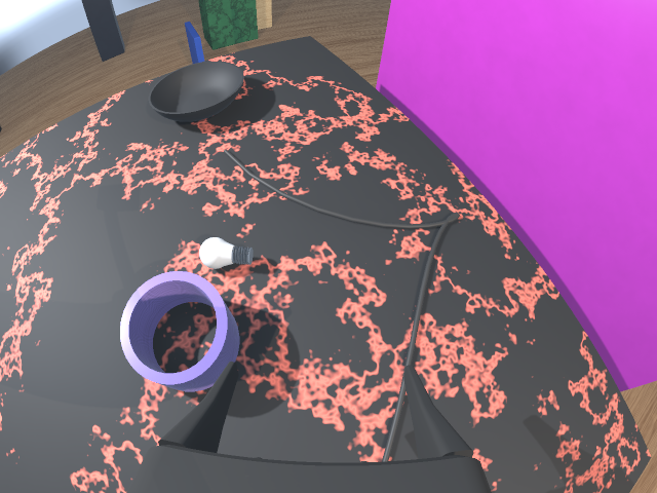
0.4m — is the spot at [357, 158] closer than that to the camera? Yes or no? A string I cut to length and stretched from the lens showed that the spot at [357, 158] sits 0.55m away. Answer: No
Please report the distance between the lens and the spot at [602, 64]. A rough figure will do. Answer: 0.41m
